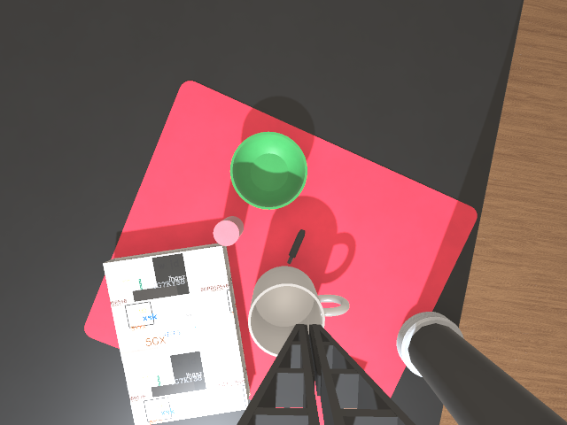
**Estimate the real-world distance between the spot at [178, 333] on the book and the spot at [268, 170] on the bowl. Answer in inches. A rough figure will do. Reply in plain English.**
Around 10 inches.

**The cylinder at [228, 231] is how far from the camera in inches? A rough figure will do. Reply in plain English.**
That's 14 inches.

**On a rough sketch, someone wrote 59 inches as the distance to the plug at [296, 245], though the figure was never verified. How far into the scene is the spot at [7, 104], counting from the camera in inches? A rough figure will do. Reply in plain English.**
Roughly 16 inches from the viewpoint.

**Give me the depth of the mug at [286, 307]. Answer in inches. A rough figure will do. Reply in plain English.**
It's 17 inches away.

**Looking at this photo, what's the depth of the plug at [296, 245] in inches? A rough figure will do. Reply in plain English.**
Around 16 inches.

